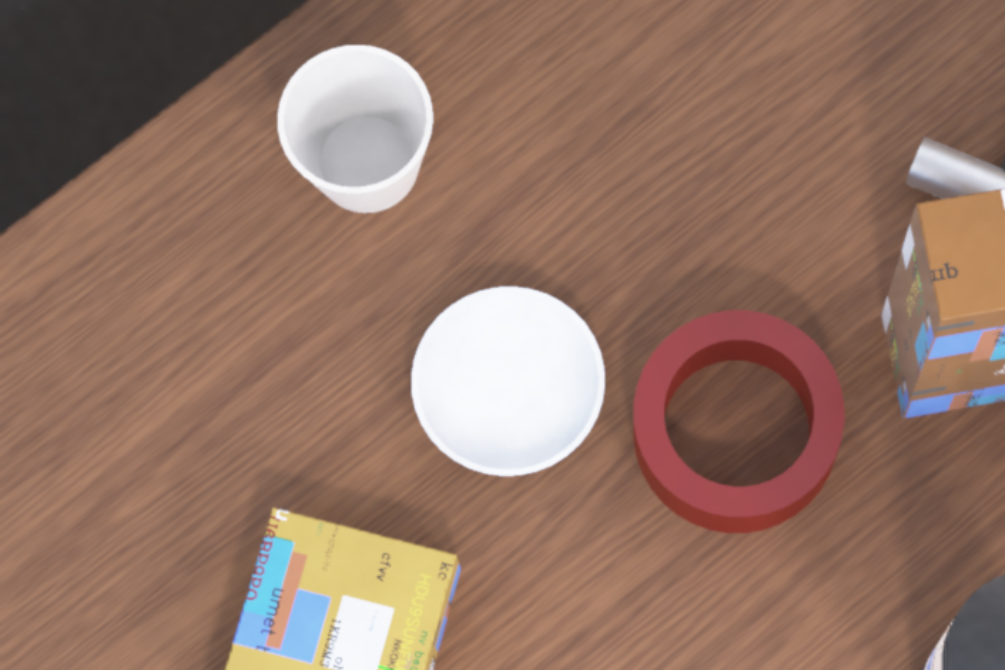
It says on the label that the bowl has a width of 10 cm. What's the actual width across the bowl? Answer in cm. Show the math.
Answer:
True size = 10.0 cm (from the question)
So the width is 10.0 cm.
